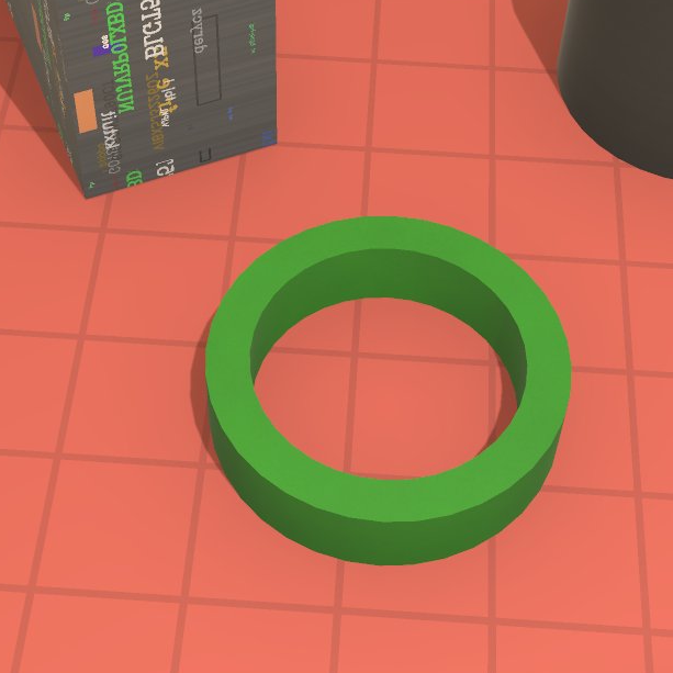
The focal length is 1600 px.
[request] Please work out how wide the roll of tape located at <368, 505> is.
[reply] 98 mm
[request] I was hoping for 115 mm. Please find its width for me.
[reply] 98 mm
